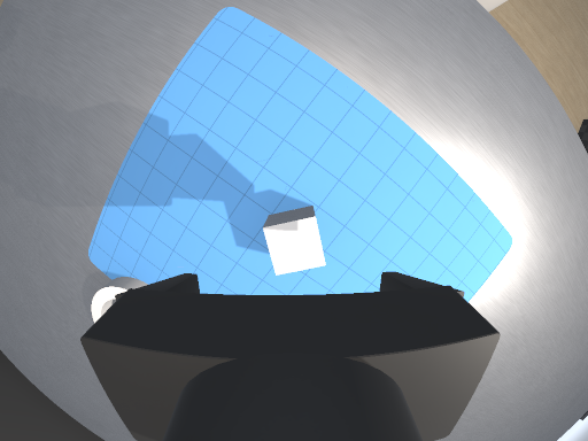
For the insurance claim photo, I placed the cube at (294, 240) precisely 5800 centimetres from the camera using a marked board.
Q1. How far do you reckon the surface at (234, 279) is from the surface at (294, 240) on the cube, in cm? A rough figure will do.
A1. Just about 9 centimetres.

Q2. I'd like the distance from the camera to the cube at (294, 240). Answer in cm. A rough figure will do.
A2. 5800 centimetres can't be right. It looks like about 20 centimetres.

